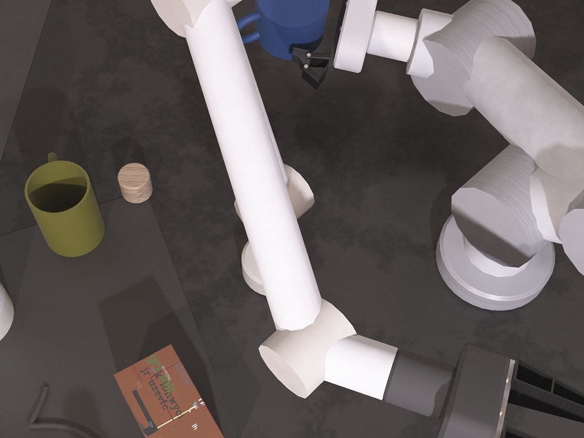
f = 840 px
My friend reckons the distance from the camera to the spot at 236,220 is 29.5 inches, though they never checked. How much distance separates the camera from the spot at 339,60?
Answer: 39.1 inches, roughly.
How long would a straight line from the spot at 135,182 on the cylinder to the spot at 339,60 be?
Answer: My estimate is 11.4 inches.
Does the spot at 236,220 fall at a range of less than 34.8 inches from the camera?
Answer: no
